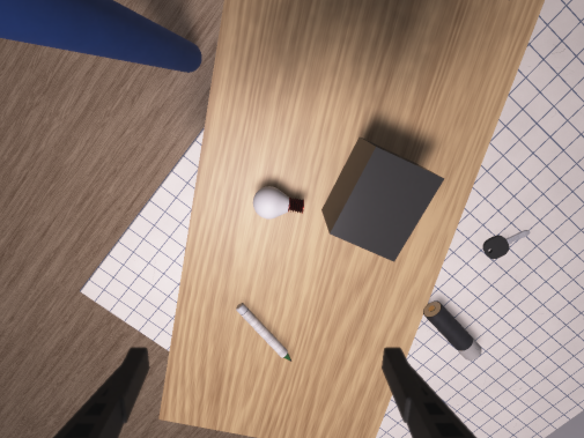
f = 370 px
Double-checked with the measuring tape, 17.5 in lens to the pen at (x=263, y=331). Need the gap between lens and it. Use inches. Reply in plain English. Relative to the camera, the pen at (x=263, y=331) sits at a depth of 17.5 in.
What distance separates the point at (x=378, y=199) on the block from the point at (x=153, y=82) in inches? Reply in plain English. A straight line from the point at (x=378, y=199) on the block to the point at (x=153, y=82) would be 46.8 in long.
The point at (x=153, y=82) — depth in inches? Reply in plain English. The camera is separated from the point at (x=153, y=82) by 49.9 in.
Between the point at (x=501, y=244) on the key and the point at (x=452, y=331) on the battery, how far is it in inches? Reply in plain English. The direct distance between the point at (x=452, y=331) on the battery and the point at (x=501, y=244) on the key works out to 4.3 in.
